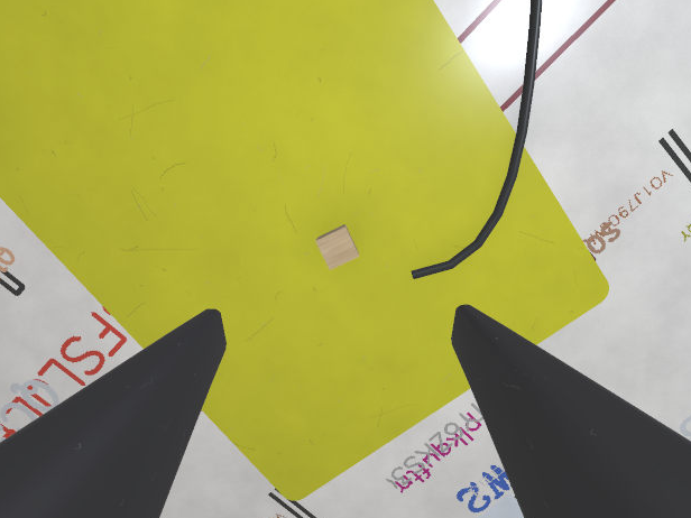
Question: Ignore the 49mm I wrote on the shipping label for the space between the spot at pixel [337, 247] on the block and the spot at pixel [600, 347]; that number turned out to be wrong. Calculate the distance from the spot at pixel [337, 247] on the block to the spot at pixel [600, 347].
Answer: ~218mm

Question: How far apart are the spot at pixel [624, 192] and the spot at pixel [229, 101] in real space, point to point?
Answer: ~277mm

